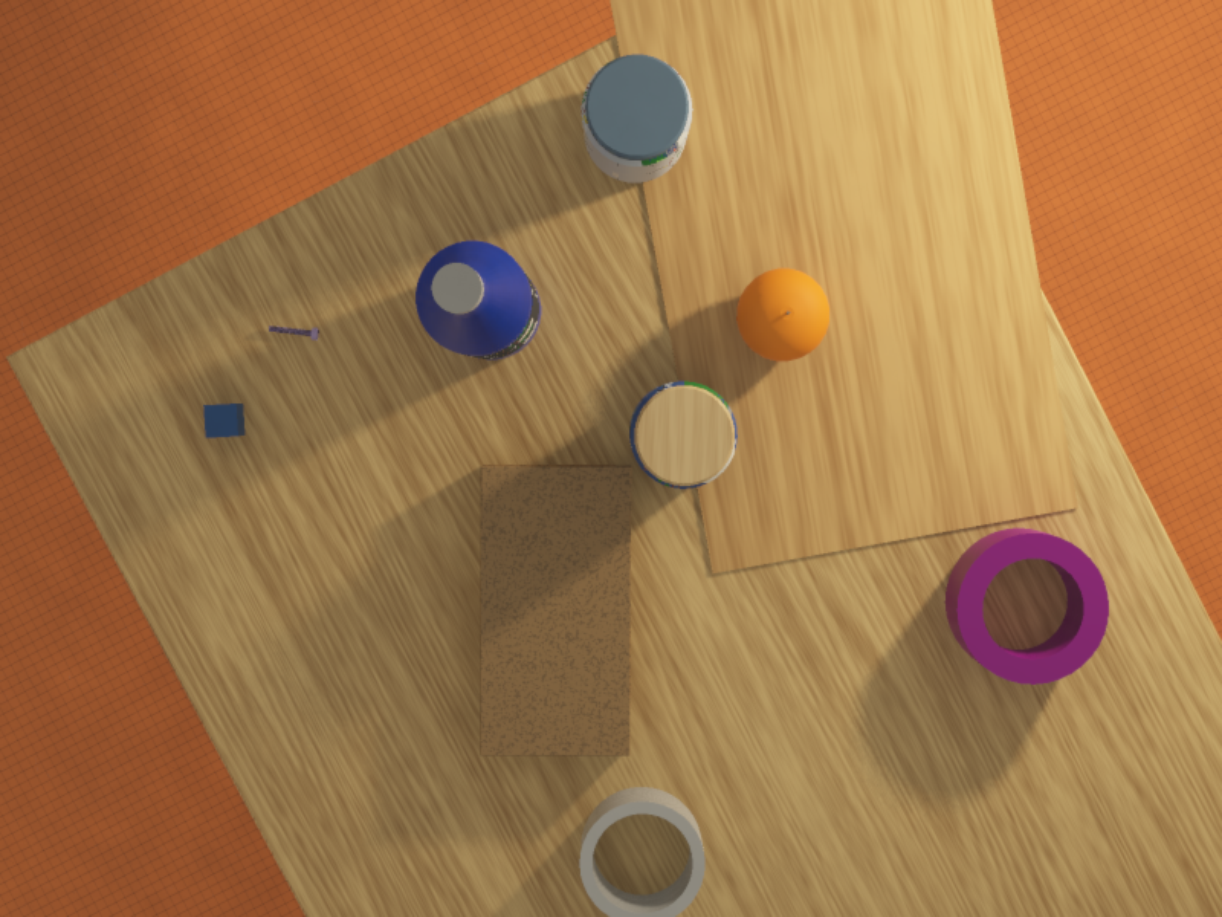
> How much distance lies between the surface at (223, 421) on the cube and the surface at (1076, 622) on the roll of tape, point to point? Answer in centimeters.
66.4
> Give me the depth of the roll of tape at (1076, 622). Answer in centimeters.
131.7
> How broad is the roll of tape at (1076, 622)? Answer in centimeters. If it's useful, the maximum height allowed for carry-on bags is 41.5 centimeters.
12.1
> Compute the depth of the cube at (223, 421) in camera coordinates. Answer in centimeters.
132.1
